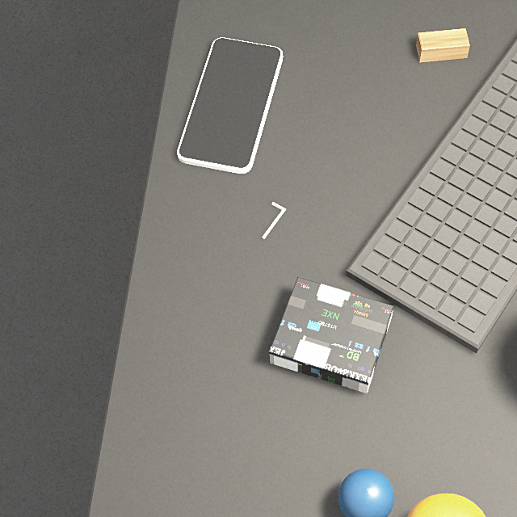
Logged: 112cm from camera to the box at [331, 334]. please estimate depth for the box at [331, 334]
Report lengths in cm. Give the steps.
Distance = 112.0 cm, as given
Answer: 112.0 cm
